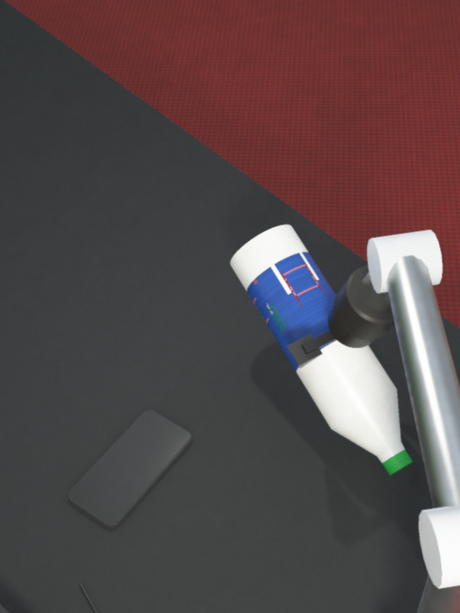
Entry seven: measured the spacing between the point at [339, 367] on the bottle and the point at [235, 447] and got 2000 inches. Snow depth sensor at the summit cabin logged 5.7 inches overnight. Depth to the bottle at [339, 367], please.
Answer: Around 43 inches.
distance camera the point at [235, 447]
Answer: Around 46.4 inches.
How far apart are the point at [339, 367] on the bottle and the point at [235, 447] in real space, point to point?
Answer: It looks closer to 7 inches, so I'd double-check that 2000 inches.
